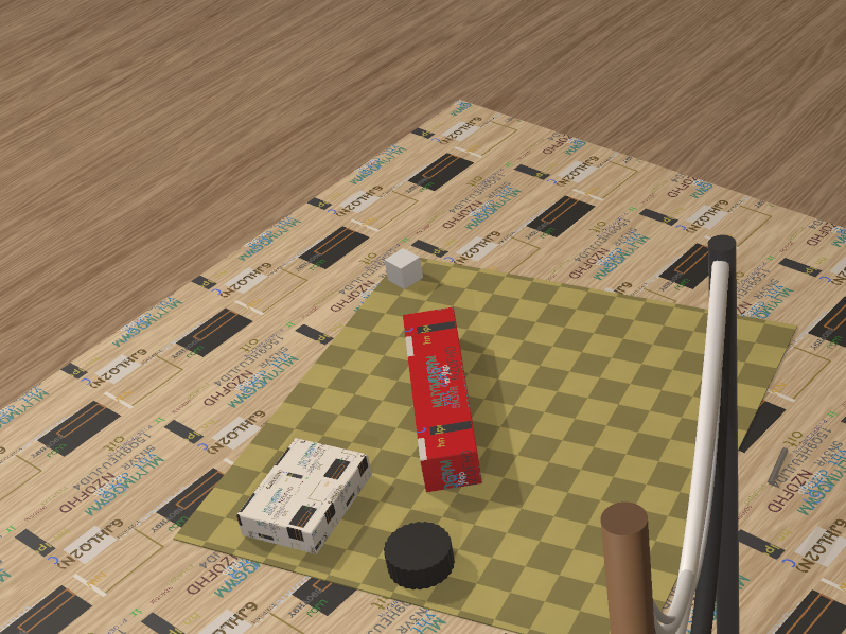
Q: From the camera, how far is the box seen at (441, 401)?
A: 1277 mm
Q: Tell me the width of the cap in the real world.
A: 50 mm
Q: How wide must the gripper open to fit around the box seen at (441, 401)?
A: 45 mm
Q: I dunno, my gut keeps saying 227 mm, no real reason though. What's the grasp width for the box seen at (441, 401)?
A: 45 mm
